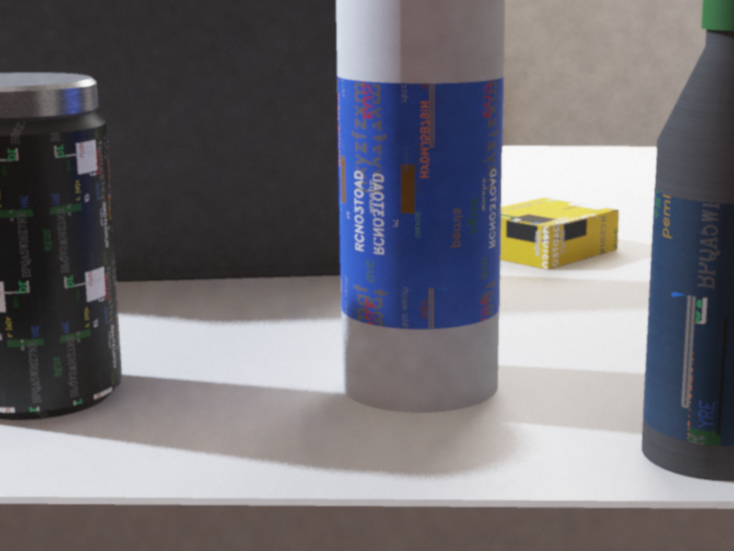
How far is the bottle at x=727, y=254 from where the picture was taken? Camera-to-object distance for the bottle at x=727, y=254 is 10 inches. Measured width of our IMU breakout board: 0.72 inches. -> 10 inches.
